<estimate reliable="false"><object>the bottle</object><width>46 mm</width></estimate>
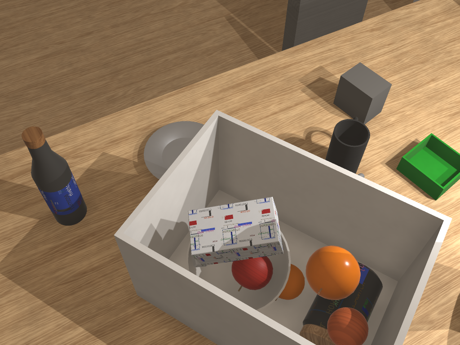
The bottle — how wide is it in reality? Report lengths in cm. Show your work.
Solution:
Depth ≈ 81.3 cm
Edges: (35, 184), (68, 167)
Span in pixels = √((68 - 35)² + (184 - 167)²) = 37 px
Focal length ≈ 500 px
Real span = depth · span in pixels / focal length = 81.3 · 37 / 500 = 6.0 cm
